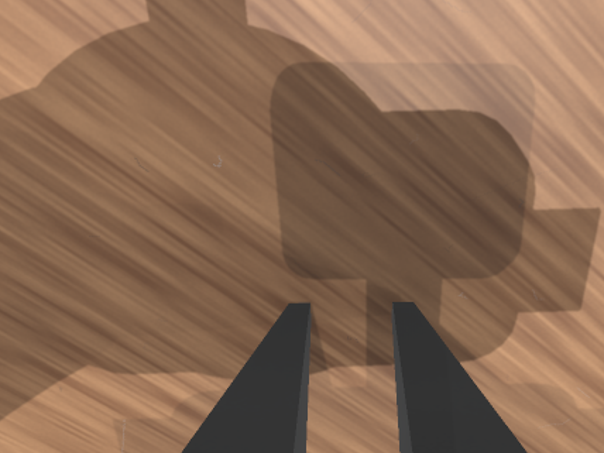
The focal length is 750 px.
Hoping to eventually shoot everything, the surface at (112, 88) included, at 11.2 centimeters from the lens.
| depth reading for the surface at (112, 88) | 13.6 centimeters |
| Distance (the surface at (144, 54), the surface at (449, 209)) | 6.4 centimeters |
